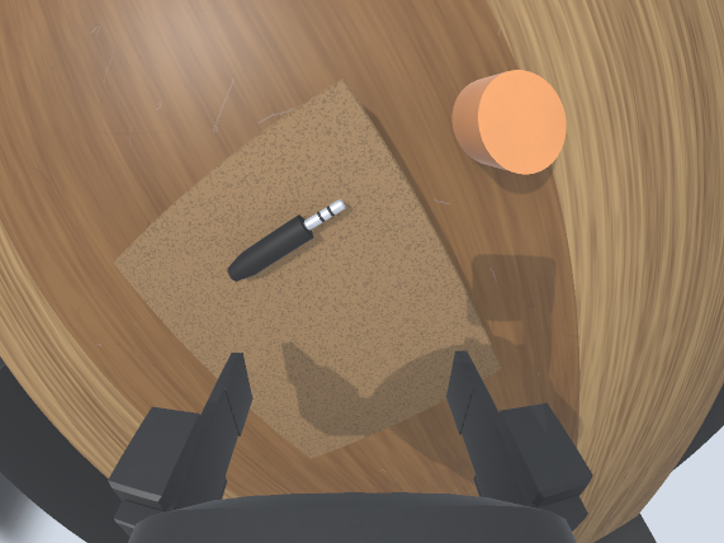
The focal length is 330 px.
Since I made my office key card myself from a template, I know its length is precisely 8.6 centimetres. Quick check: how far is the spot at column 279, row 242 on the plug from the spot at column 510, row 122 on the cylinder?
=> That's roughly 8.8 centimetres.
